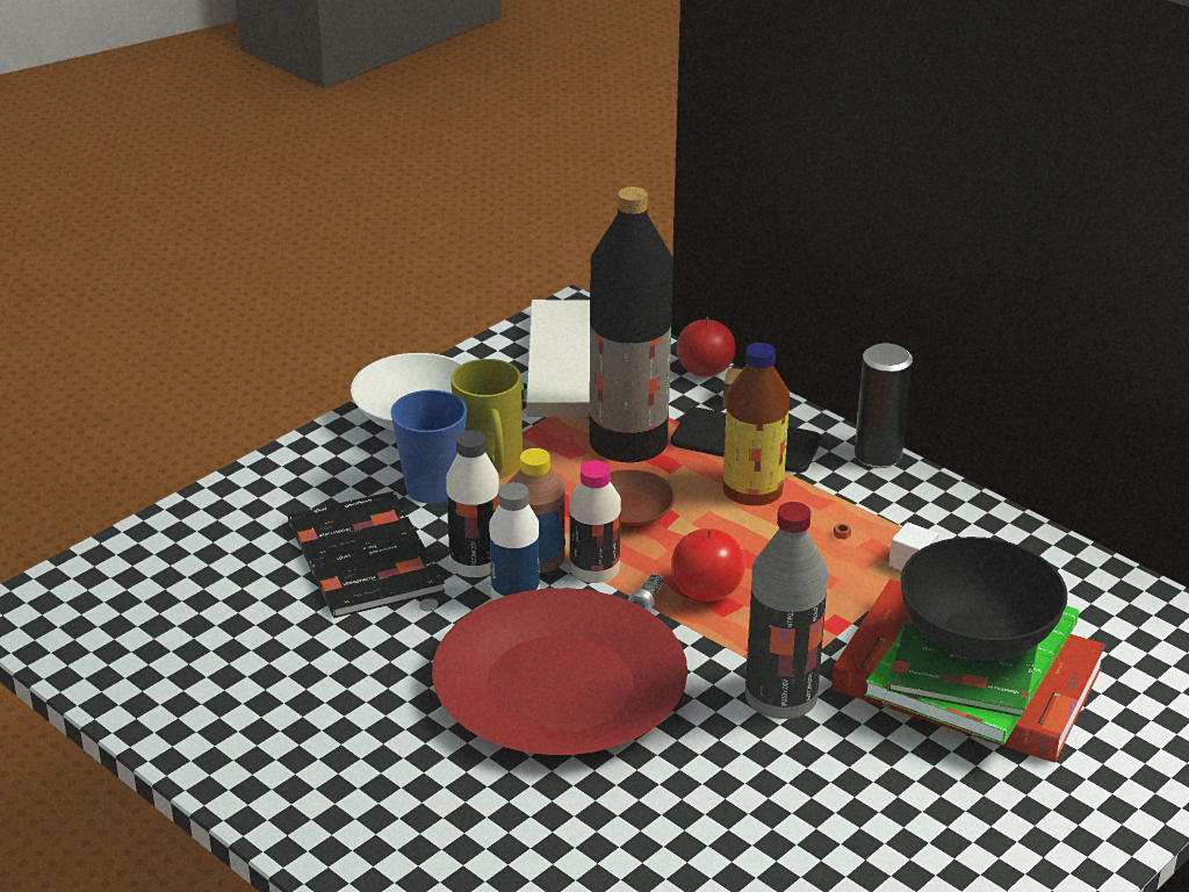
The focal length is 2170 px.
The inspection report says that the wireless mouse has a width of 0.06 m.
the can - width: 0.05 m
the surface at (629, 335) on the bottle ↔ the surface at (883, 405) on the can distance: 0.29 m
